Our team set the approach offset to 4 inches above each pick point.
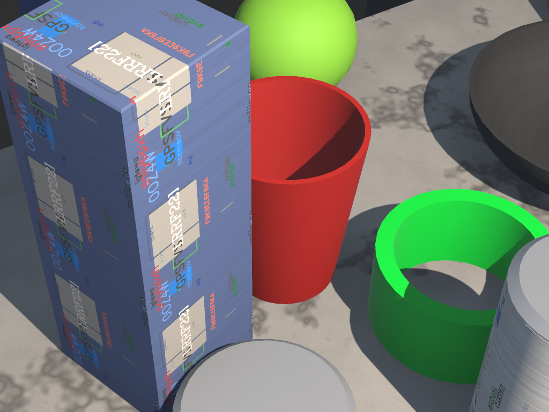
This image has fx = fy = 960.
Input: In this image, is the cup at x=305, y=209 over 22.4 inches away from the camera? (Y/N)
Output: N
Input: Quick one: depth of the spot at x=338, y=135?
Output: 19.9 inches
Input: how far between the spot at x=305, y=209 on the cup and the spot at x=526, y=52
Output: 10.2 inches
